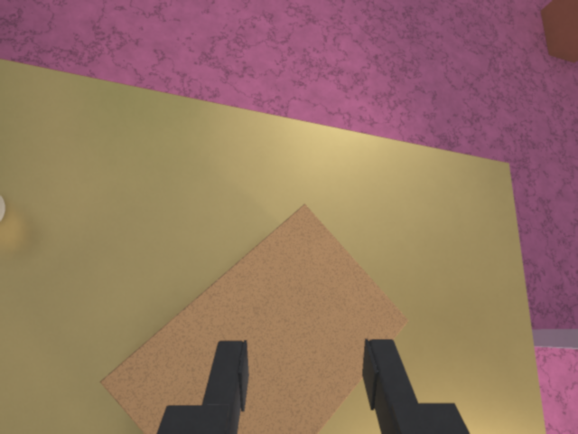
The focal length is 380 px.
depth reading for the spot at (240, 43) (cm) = 150.2
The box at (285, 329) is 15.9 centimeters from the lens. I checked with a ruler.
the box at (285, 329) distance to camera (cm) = 15.9
